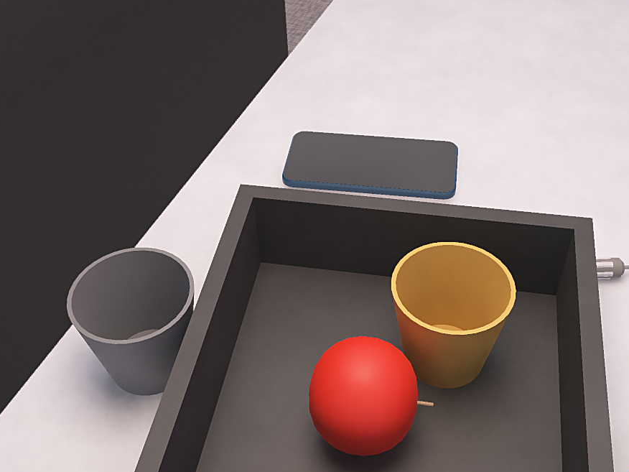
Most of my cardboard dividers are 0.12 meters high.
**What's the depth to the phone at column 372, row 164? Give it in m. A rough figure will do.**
About 0.73 meters from the camera.

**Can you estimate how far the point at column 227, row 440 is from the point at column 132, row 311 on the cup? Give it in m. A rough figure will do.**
I'd say 0.12 meters.

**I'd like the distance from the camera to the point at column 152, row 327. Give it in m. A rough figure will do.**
About 0.61 meters.

